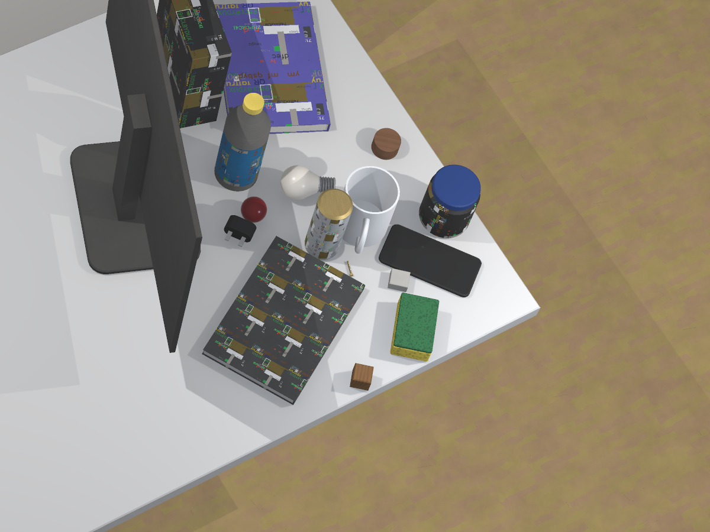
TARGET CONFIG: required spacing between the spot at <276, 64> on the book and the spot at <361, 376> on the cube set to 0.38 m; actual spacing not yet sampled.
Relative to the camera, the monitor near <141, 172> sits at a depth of 3.36 m.
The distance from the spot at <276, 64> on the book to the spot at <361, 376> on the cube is 0.55 m.
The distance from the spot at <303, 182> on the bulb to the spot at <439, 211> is 0.21 m.
